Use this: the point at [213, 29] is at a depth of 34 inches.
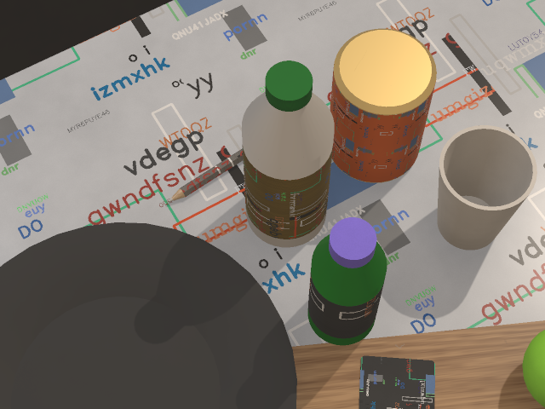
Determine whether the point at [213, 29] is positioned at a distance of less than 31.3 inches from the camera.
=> No.
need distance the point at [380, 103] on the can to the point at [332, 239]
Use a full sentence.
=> The point at [380, 103] on the can and the point at [332, 239] are 4.6 inches apart.
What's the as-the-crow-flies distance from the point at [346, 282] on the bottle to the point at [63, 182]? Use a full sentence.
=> The direct distance between the point at [346, 282] on the bottle and the point at [63, 182] works out to 10 inches.
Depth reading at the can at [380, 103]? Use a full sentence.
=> Along the camera's viewing axis, the can at [380, 103] is 27.9 inches out.
